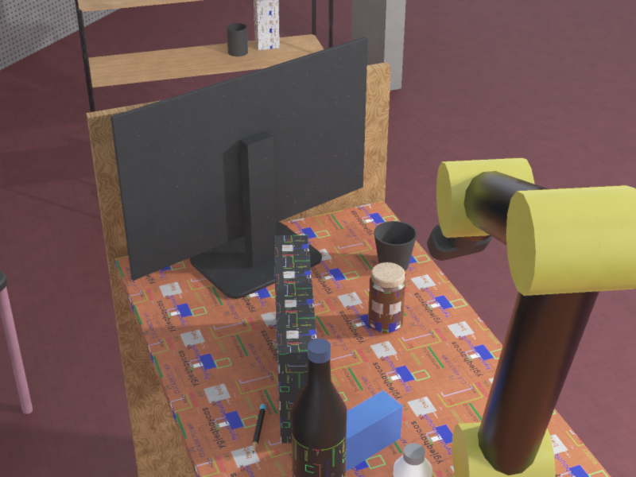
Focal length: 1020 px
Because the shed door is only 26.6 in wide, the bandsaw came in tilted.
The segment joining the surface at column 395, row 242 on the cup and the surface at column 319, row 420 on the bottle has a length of 27.2 in.
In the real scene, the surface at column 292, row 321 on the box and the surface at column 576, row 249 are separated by 24.5 in, point to point.
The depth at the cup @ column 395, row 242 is 78.4 in.
